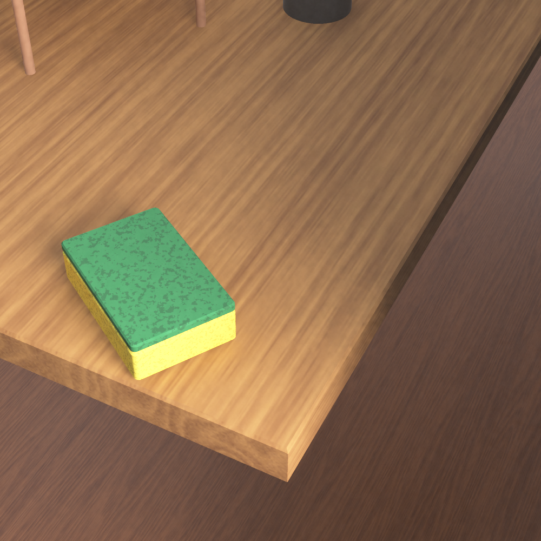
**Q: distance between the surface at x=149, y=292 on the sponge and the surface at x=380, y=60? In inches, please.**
~13 inches

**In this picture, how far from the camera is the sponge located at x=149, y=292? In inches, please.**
~23 inches

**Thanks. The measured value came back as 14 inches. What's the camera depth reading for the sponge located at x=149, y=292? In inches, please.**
14 inches

